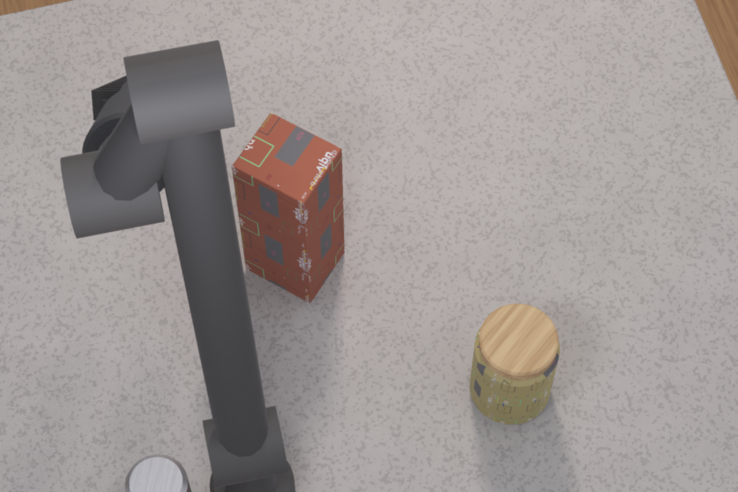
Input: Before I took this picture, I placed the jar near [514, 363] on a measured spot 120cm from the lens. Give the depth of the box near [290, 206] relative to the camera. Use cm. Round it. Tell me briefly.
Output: In camera coordinates, the box near [290, 206] has a depth of 120cm.
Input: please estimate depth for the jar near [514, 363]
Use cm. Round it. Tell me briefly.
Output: The jar near [514, 363] has a depth from the camera of 120cm.
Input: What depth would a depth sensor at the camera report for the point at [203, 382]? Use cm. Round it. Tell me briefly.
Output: Measured from the camera, the point at [203, 382] is 129cm away.
